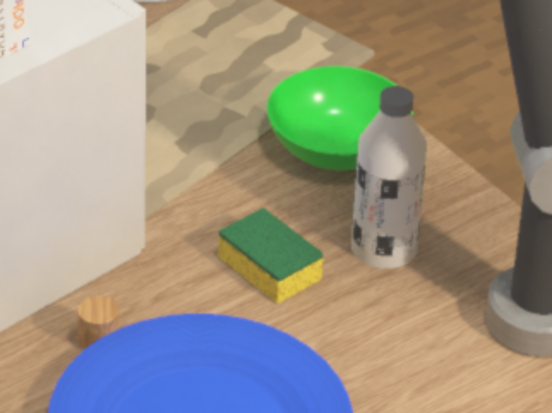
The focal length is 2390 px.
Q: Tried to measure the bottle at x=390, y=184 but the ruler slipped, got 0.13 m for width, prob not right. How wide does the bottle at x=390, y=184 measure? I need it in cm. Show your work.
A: Distance ≈ 215.8 cm
Endpoints: (358, 174), (423, 179)
Size in pixels = √((423 - 358)² + (179 - 174)²) = 65 px
Physical size = distance × size in pixels / focal length = 215.8 × 65 / 2390 = 5.9 cm
